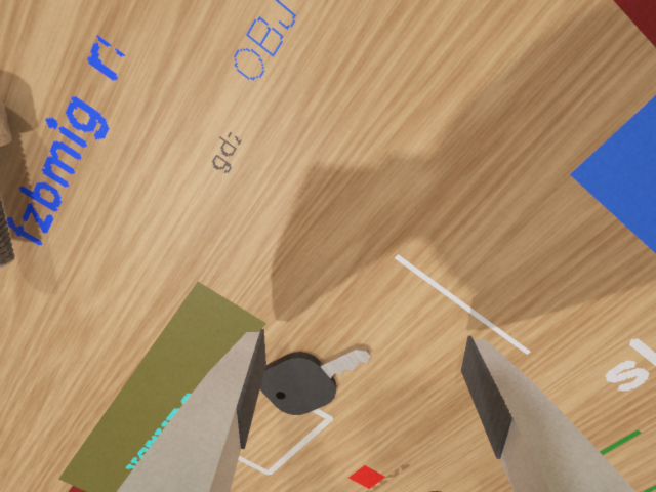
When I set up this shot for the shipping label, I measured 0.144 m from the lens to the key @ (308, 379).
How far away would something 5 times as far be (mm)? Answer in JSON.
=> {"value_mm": 720}
